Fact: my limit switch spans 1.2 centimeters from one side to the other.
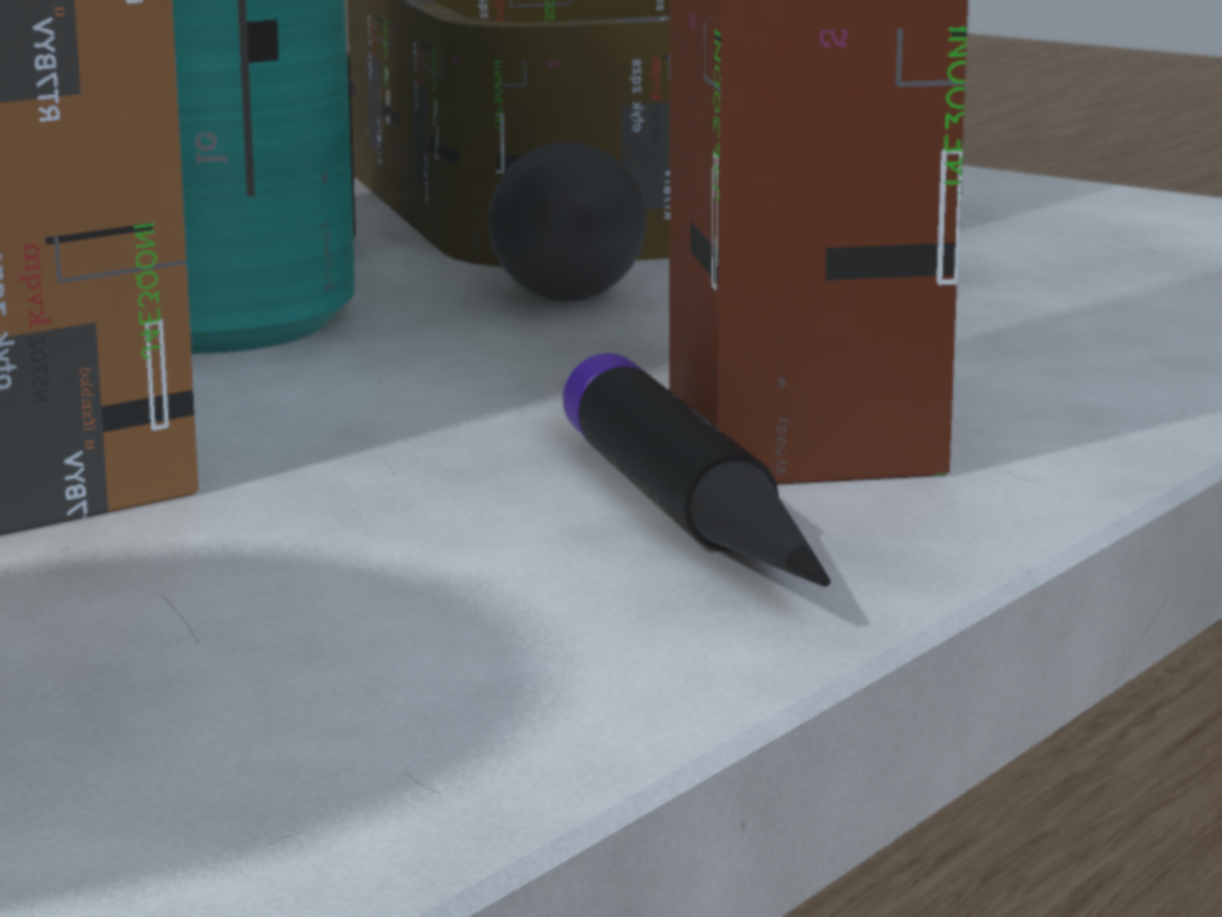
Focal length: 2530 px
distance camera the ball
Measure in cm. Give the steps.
Real size: about 3.2 cm
Edge pixels: (489, 221), (645, 221)
Size in pixels = 645 - 489 = 156 px
Distance from the camera = focal length * real size / size in pixels = 2530 * 3.2 / 156 = 51.9 cm
